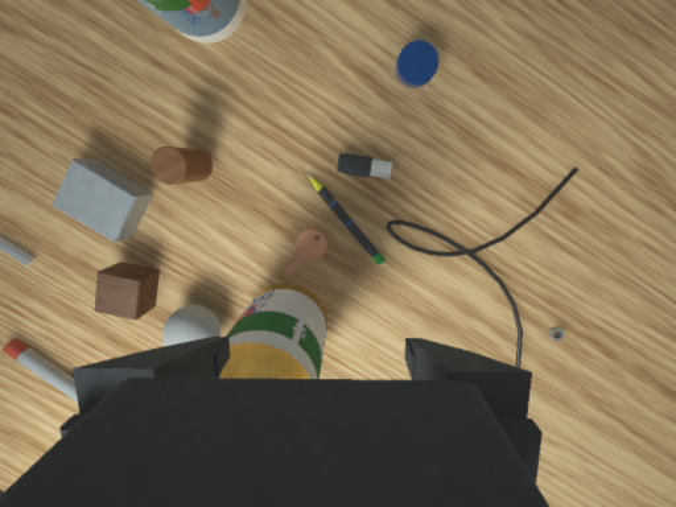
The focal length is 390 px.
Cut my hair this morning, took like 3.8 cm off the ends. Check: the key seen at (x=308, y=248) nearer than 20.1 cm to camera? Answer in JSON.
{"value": false}
